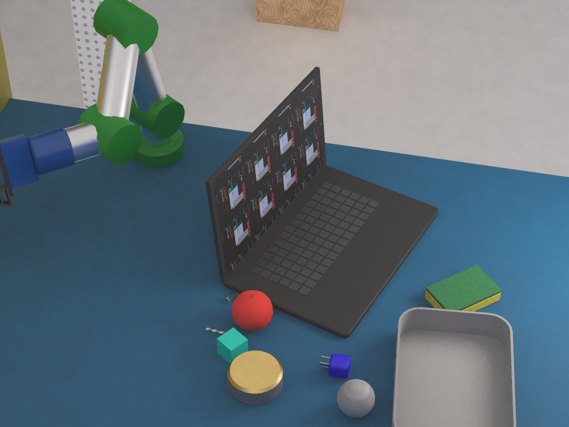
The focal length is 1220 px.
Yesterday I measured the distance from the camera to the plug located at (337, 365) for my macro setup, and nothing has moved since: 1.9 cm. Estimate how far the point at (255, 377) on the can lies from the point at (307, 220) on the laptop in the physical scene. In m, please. 0.38 metres
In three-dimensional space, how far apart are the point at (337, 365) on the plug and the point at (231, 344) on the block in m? 0.17 metres
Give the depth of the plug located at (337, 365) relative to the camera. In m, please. 1.9 cm can't be right. It looks like about 1.87 metres.
